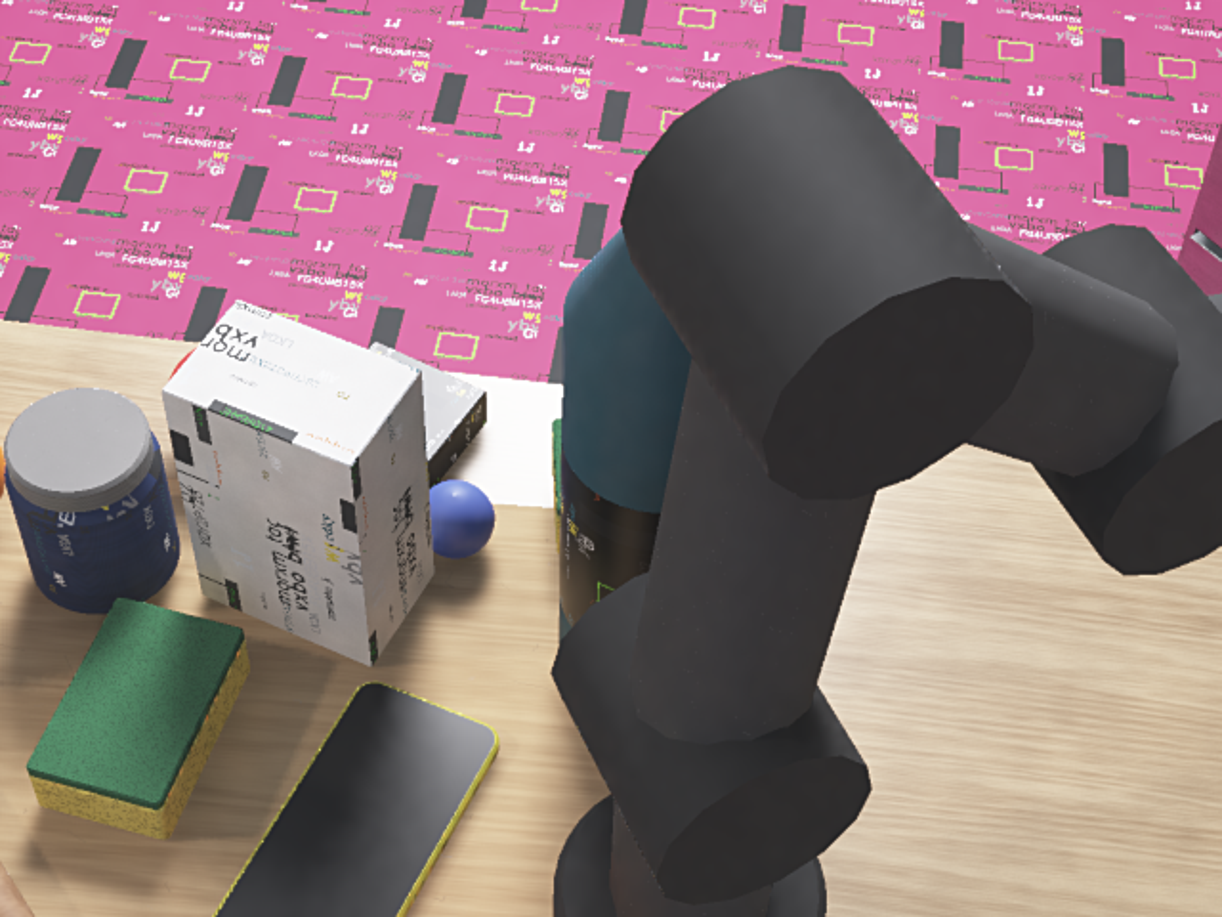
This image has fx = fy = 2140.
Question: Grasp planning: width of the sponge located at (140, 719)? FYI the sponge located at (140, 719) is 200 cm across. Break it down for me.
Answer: 200 cm can't be right, so I'll go by the picture.
Distance ≈ 100.3 cm
Edges: (72, 683), (211, 750)
Size in pixels = √((211 − 72)² + (750 − 683)²) = 154 px
Physical size = distance × size in pixels / focal length = 100.3 × 154 / 2140 = 7.2 cm
